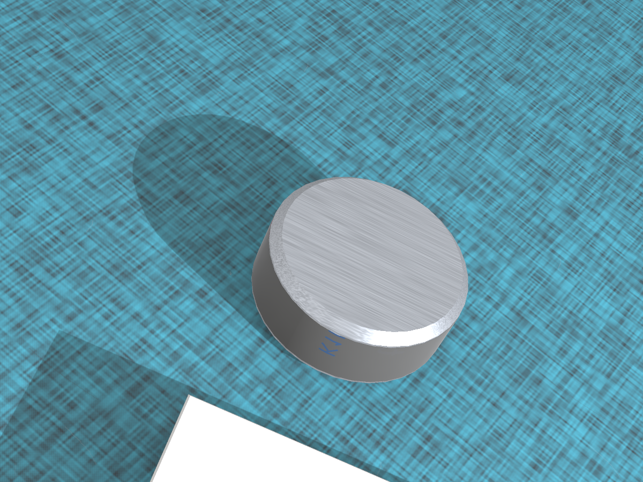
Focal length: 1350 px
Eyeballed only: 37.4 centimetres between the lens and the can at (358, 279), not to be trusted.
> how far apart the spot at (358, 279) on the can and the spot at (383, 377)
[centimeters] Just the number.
4.2
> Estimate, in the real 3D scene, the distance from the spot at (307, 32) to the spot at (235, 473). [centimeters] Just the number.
27
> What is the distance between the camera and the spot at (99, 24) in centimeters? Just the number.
62.4
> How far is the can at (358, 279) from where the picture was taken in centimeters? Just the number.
53.1
